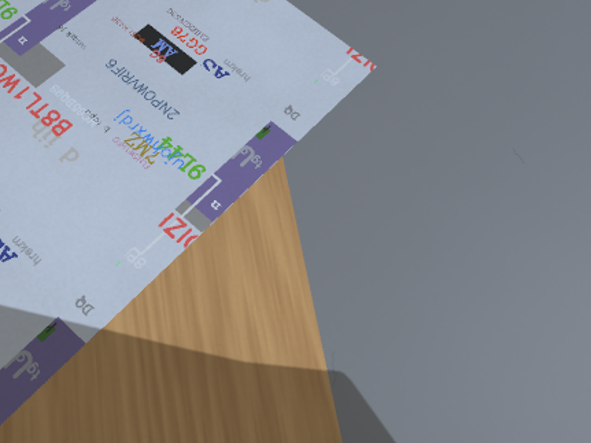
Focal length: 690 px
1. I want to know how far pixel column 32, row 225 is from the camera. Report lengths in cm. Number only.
13.3
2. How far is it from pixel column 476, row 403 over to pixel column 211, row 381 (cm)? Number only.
4.8
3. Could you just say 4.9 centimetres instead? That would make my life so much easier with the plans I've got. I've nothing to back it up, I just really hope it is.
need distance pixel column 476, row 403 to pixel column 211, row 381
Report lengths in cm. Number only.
4.8
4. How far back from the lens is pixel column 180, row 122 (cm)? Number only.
14.5
